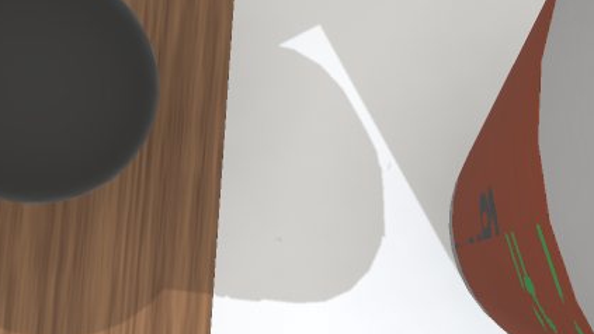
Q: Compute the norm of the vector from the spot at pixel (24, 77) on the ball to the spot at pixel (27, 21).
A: About 0.011 m.
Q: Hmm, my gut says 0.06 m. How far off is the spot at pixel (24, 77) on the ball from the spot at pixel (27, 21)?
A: About 0.011 m.
